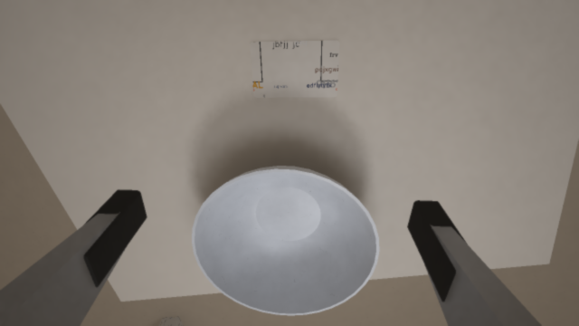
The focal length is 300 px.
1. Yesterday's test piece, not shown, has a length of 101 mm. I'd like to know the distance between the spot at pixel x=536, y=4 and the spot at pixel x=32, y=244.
About 2273 mm.
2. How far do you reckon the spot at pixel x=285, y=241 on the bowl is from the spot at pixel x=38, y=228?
About 1867 mm.
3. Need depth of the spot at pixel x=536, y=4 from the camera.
About 263 mm.
